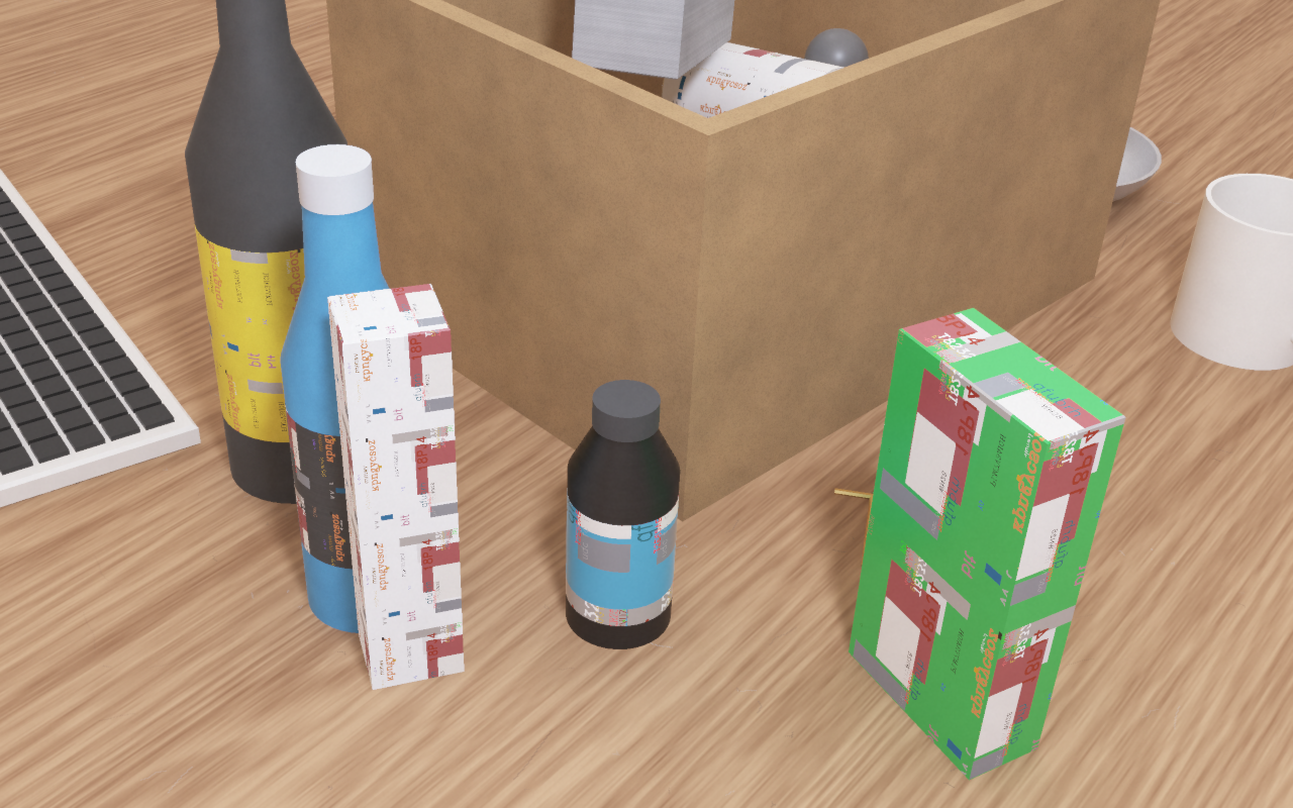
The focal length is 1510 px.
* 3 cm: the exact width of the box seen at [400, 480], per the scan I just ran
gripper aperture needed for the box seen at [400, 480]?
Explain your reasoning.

True size = 3.0 cm (as stated)
So the width is 3.0 cm.
